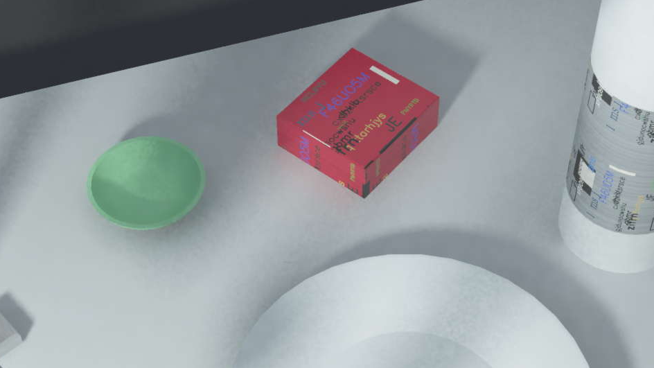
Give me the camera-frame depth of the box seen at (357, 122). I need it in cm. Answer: Estimated at 93.8 cm.
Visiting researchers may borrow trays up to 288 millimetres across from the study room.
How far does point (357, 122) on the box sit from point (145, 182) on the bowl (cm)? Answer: Around 14.5 cm.
